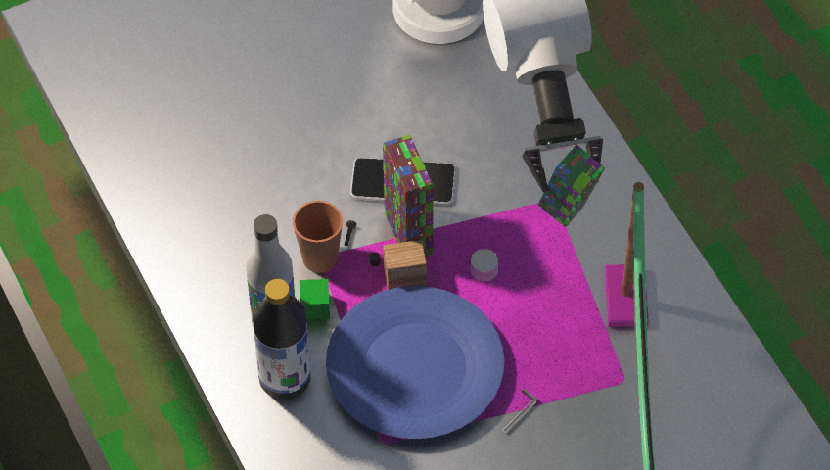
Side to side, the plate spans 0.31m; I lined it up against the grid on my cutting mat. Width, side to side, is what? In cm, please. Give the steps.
Real span = 31.0 cm (as stated)
Answer: 31.0 cm
